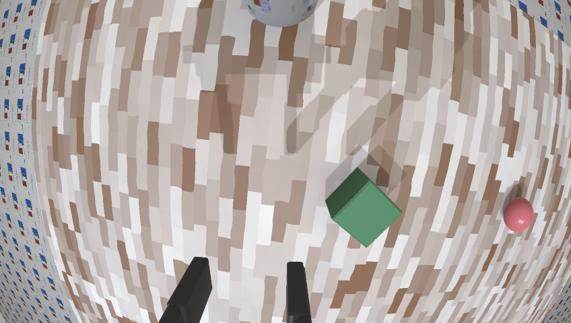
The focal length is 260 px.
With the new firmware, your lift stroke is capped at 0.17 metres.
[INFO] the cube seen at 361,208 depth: 0.192 metres
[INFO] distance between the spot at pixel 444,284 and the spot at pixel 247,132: 0.305 metres
